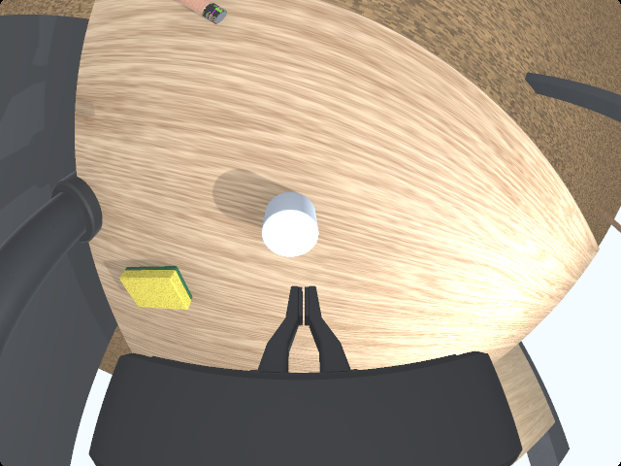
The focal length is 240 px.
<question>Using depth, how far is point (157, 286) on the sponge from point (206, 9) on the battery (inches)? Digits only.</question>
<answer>11.8</answer>
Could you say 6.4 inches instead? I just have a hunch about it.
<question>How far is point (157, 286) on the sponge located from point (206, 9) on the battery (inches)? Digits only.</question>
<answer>11.8</answer>
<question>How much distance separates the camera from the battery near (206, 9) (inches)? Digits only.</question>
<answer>4.5</answer>
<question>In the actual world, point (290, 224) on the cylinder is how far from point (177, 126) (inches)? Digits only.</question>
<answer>5.5</answer>
